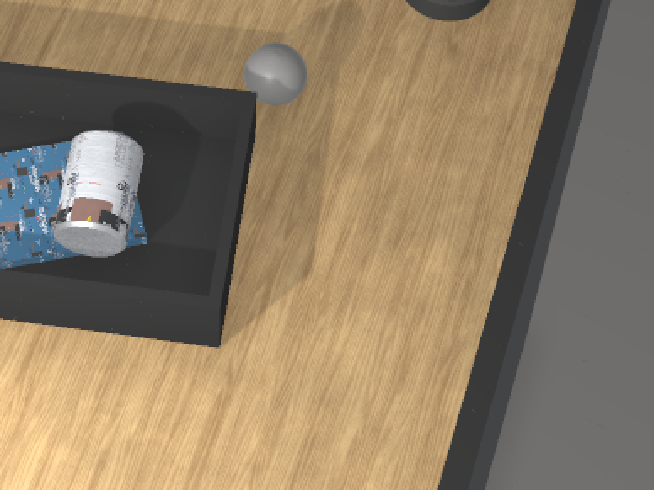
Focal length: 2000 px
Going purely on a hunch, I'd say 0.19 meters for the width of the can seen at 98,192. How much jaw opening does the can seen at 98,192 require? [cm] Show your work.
Depth ≈ 198.0 cm
Edges: (62, 185), (133, 200)
Span in pixels = √((133 − 62)² + (200 − 185)²) = 73 px
Physical span = depth × span in pixels / focal length = 198.0 × 73 / 2000 = 7.2 cm
